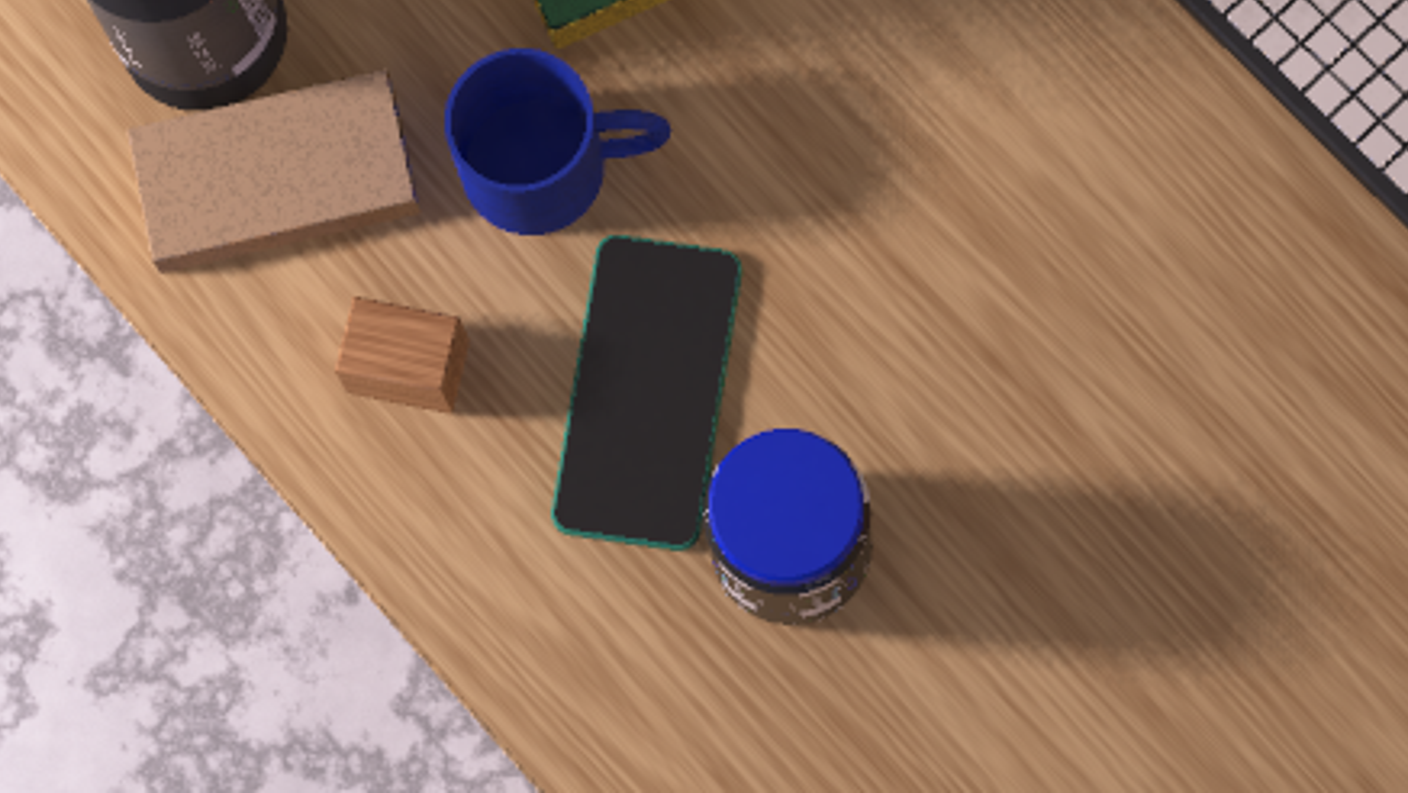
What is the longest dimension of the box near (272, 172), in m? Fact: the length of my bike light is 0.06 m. 0.14
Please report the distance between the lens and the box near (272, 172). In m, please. 2.29
